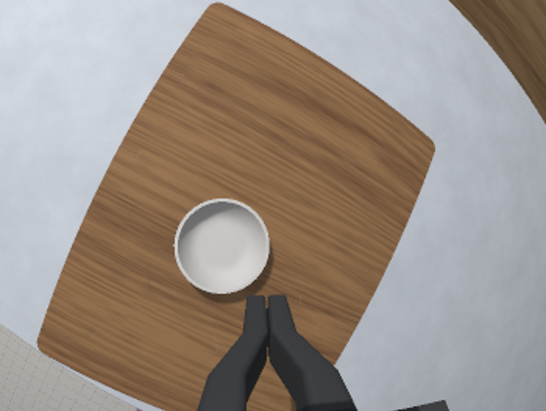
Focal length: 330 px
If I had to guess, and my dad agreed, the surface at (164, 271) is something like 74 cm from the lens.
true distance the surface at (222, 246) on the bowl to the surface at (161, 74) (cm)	18
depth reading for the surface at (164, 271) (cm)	30
